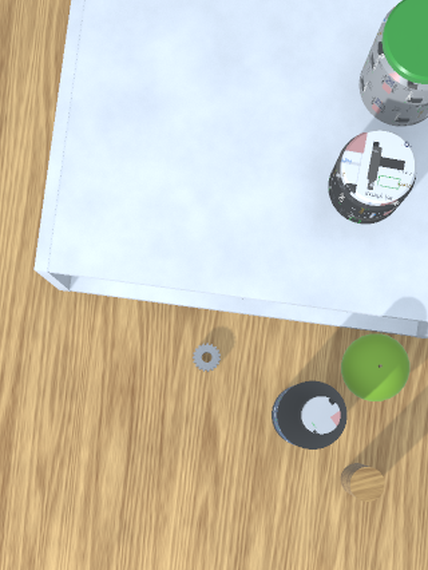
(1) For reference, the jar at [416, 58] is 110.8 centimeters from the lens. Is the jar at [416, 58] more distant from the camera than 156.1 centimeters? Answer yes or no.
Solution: no
